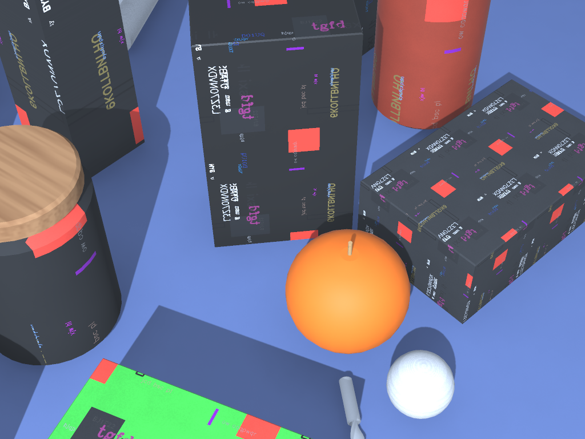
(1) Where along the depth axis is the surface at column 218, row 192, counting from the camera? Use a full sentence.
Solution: Along the camera's viewing axis, the surface at column 218, row 192 is 0.576 metres out.
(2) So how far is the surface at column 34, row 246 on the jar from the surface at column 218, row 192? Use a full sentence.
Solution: Taking depth into account, the surface at column 34, row 246 on the jar and the surface at column 218, row 192 are 0.141 metres apart.
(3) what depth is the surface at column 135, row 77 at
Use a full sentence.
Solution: The camera is separated from the surface at column 135, row 77 by 0.746 metres.
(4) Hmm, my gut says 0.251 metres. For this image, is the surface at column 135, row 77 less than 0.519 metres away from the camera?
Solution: no
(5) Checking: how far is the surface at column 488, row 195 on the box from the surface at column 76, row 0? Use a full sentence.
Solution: Measured in 3D, the distance from the surface at column 488, row 195 on the box to the surface at column 76, row 0 is 0.293 metres.
